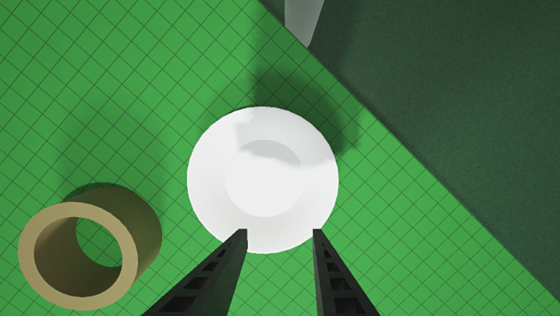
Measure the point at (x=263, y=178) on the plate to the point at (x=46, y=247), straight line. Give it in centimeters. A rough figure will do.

around 21 cm

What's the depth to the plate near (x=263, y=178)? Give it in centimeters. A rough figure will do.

around 28 cm

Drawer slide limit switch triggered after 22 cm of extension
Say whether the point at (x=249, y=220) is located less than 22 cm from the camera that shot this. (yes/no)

no

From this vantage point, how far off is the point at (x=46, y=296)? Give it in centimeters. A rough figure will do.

around 26 cm

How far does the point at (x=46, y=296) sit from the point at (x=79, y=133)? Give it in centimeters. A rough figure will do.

around 15 cm

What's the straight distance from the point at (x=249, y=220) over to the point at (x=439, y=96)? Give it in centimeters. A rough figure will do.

around 94 cm

